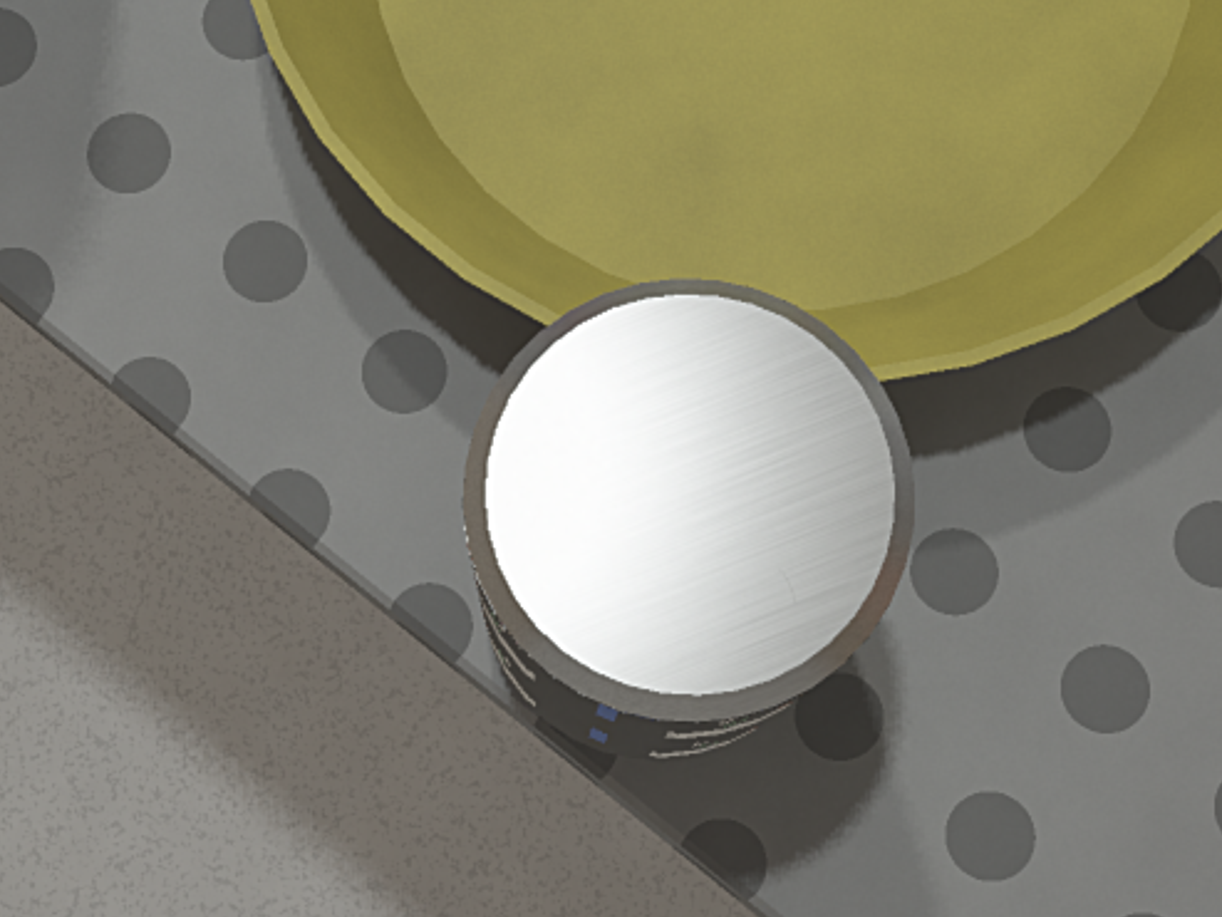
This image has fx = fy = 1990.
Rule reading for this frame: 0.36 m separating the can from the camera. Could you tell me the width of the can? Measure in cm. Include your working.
Distance: about 36.0 cm (your figure)
Edges: (485, 609), (890, 406)
Span in the image = sqrt((890 - 485)^2 + (609 - 406)^2) = 453 px
True span = distance * span in the image / focal length = 36.0 * 453 / 1990 = 8.2 cm
